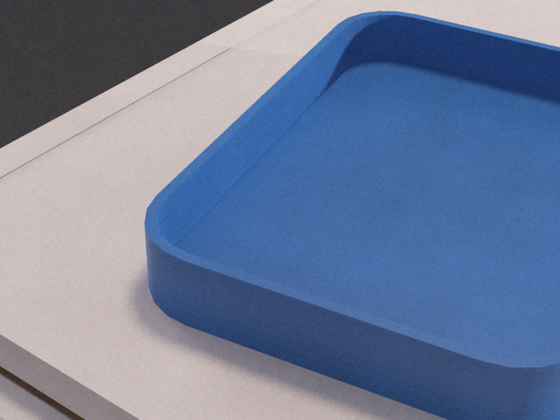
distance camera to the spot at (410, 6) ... 442 millimetres
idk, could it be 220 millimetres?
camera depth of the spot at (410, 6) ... 442 millimetres
